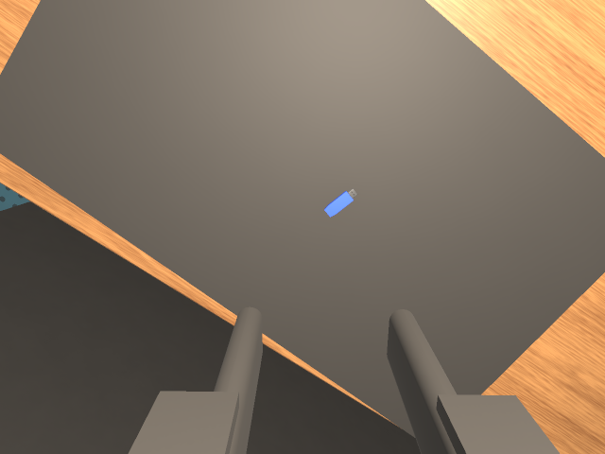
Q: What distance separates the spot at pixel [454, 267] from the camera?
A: 470 mm.
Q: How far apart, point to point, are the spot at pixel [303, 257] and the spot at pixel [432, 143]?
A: 177 mm.
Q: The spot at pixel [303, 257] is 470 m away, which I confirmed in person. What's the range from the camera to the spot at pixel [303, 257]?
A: About 470 mm, going by the photo. Is 470 m a typo?
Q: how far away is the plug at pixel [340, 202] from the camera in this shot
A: 449 mm.
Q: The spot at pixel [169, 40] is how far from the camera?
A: 417 mm.
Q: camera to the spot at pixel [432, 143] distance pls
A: 437 mm.
